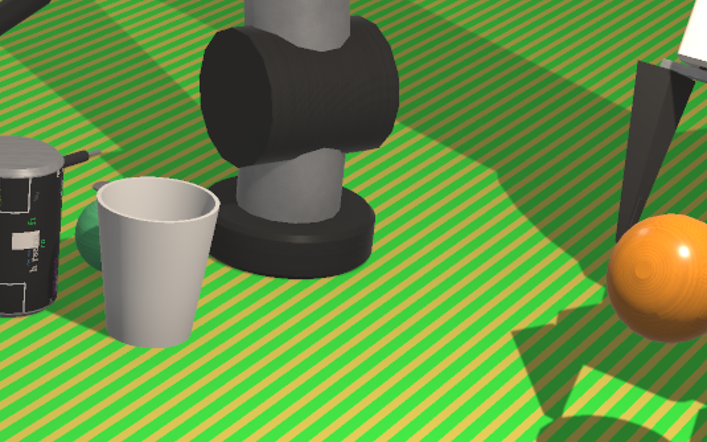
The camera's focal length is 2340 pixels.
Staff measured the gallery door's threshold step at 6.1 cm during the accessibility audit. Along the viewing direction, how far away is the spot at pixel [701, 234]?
About 139 cm
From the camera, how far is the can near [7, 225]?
About 159 cm
